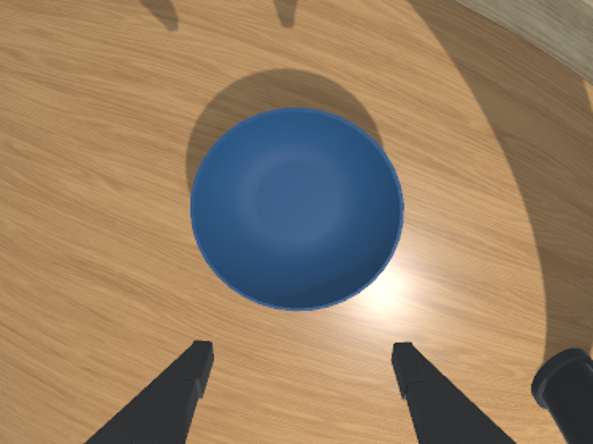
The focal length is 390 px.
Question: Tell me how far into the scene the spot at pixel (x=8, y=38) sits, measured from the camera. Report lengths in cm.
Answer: Around 29 cm

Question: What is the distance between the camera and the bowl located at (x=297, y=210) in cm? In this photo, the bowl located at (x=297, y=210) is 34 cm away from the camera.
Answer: 34 cm

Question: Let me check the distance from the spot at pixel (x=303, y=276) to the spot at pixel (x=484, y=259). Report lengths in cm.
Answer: Around 18 cm

